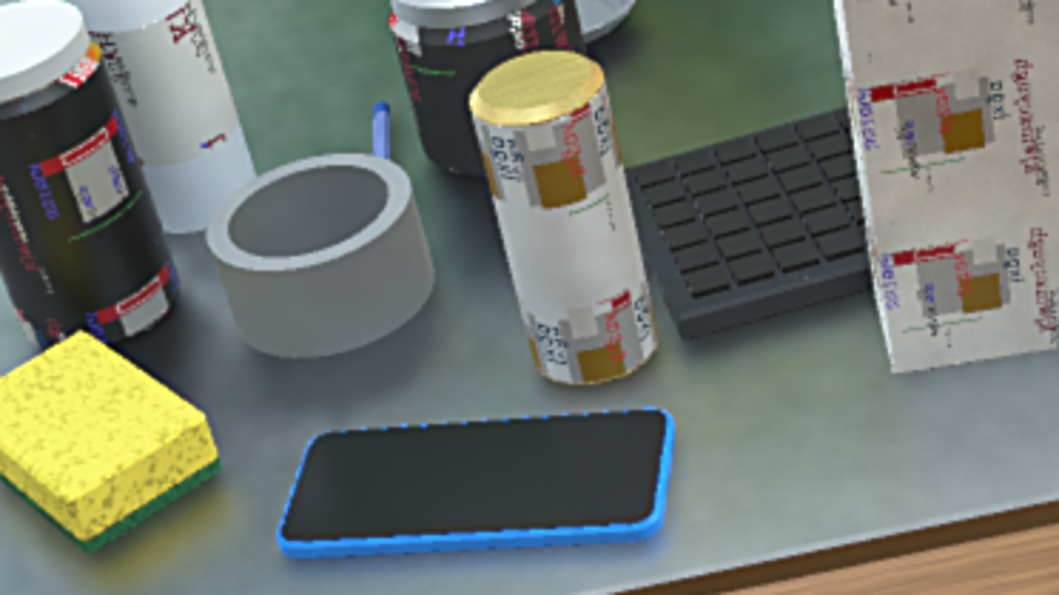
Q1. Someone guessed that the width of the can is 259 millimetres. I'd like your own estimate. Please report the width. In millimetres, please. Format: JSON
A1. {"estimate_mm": 51}

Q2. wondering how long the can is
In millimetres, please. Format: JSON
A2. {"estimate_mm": 139}

